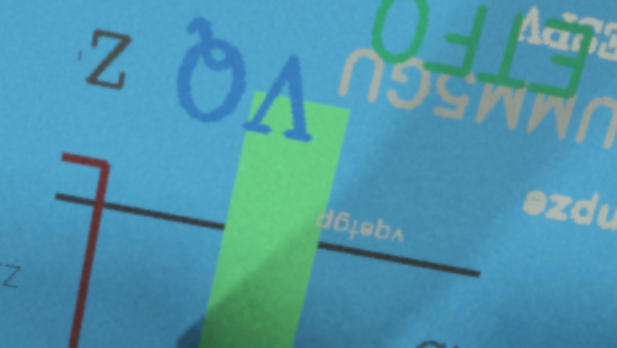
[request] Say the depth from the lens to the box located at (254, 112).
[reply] 112 millimetres.
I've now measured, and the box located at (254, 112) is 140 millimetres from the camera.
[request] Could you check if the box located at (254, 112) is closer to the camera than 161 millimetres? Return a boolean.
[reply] True
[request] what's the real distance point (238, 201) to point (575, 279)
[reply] 50 millimetres.
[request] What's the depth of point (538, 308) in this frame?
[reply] 153 millimetres.
